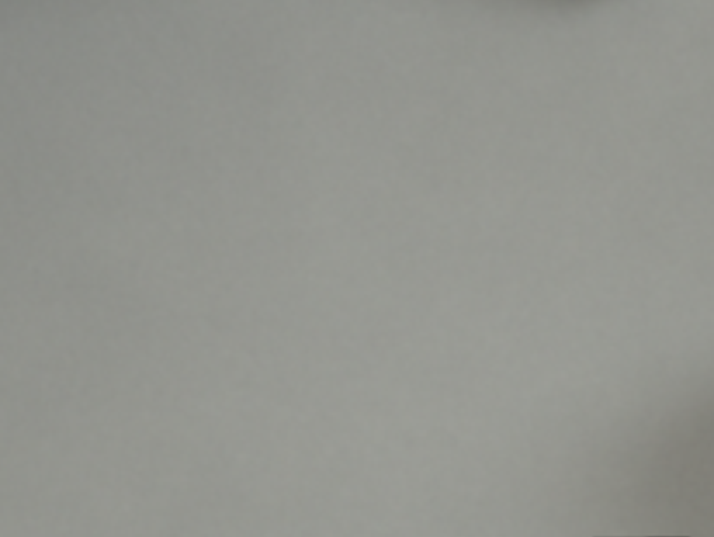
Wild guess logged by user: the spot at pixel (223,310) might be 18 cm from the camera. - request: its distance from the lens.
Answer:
24.7 cm
